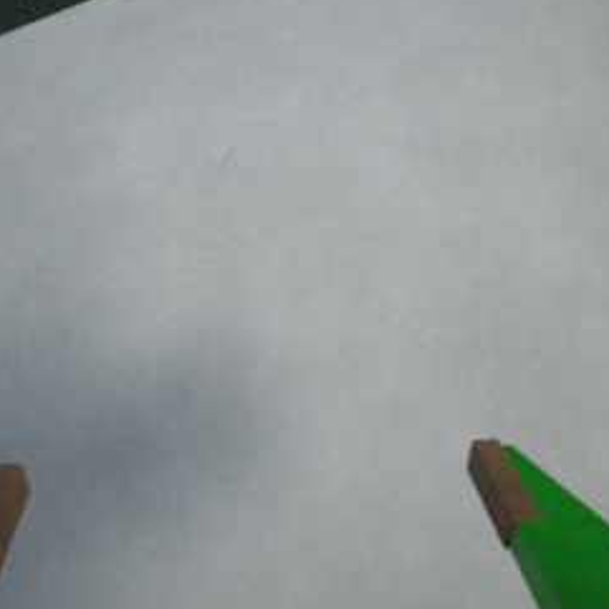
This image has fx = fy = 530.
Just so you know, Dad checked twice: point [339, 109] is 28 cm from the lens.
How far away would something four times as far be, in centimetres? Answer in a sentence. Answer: That would be 112 cm.
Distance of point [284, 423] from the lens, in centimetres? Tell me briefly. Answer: Depth: 25.4 cm.
